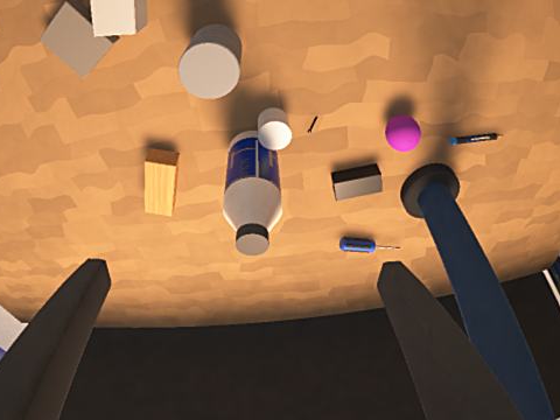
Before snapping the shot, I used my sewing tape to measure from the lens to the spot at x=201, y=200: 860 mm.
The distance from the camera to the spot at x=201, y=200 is 860 mm.
